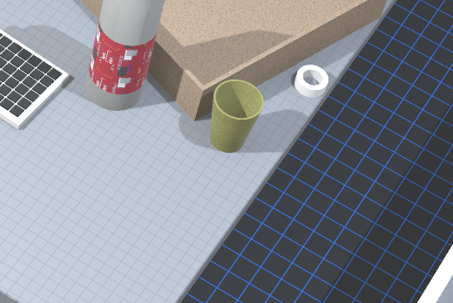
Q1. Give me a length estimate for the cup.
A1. 0.4 feet

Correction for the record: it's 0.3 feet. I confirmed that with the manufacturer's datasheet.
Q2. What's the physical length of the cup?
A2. 0.3 feet

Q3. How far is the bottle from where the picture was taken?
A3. 8.2 feet

